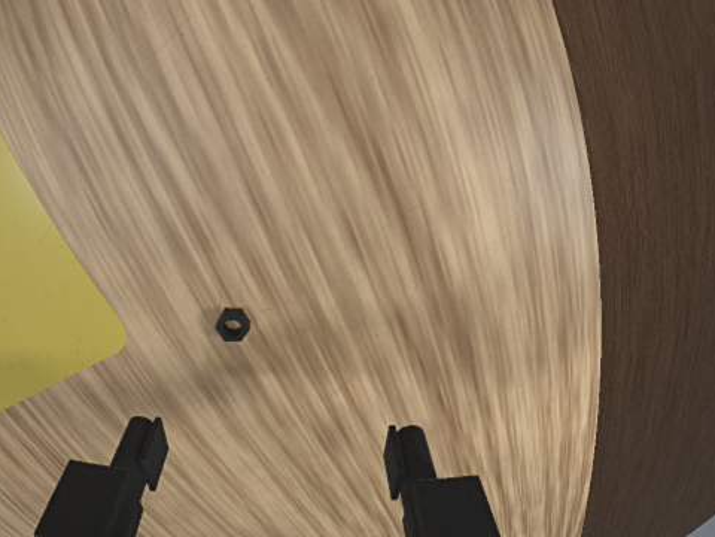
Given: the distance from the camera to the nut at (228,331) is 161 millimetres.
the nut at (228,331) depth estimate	161 millimetres.
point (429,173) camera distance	152 millimetres.
